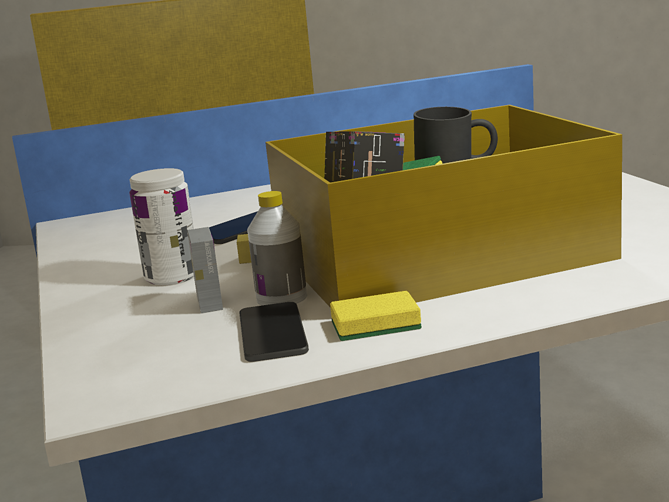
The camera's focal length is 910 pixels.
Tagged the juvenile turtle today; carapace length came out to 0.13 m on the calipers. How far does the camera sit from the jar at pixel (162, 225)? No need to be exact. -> roughly 1.26 m
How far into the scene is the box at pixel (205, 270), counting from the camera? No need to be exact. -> roughly 1.16 m
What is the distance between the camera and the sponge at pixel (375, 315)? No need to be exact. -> roughly 1.05 m
